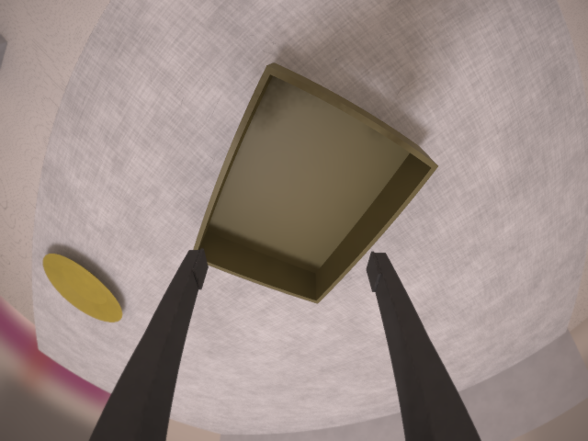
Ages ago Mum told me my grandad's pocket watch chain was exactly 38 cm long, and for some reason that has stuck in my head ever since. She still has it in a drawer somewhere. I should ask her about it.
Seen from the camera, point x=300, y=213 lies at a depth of 24 cm.
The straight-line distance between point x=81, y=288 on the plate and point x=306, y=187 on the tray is 41 cm.
